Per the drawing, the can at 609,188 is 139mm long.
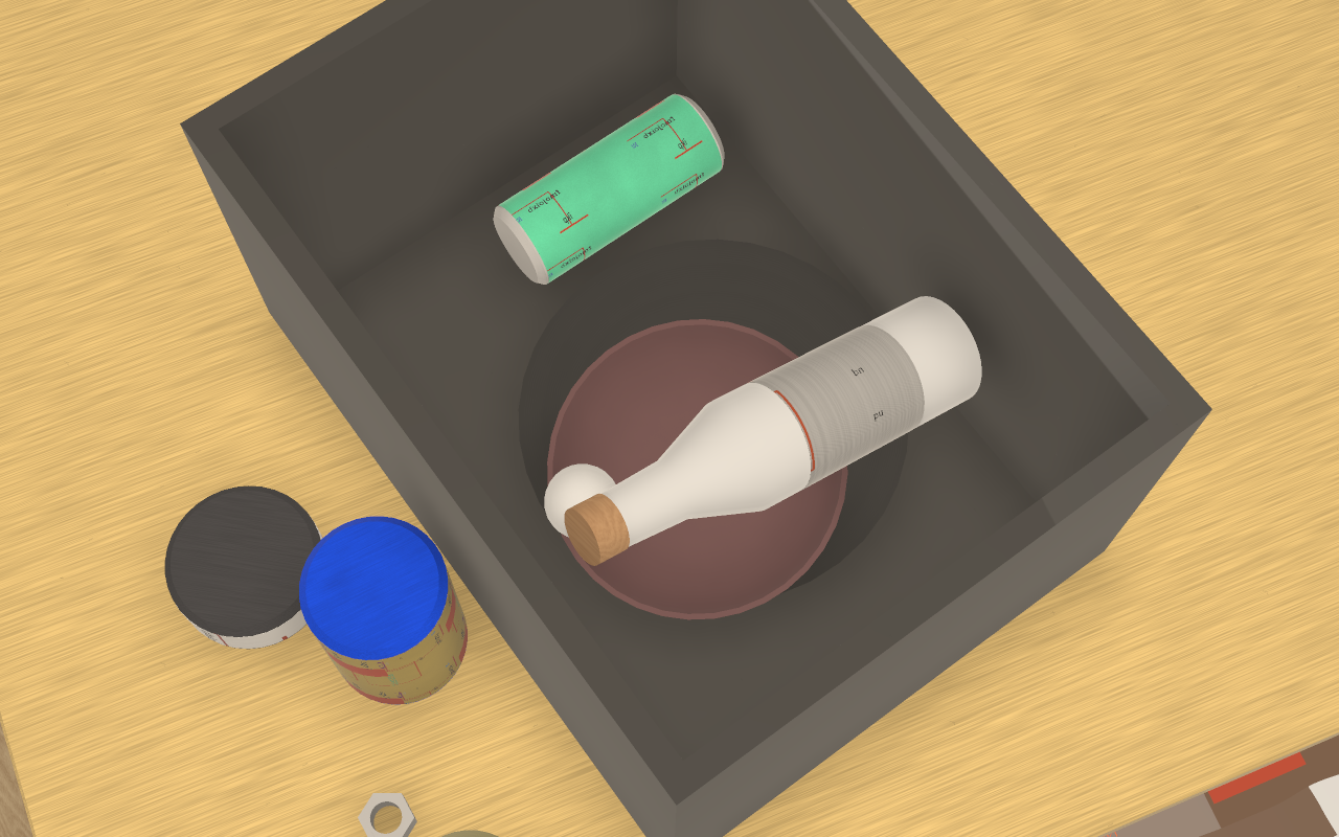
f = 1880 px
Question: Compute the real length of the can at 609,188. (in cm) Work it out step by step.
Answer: True size ~ 13.9 cm (your figure)
No estimate is needed, so the answer is 13.9 cm.
